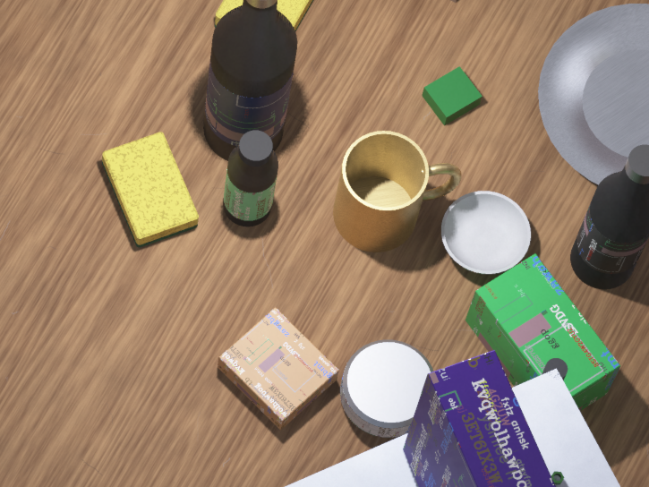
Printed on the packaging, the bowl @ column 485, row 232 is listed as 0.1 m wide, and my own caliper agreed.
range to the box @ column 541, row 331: 3.39 m
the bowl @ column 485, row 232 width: 0.1 m
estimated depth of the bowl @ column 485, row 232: 3.54 m
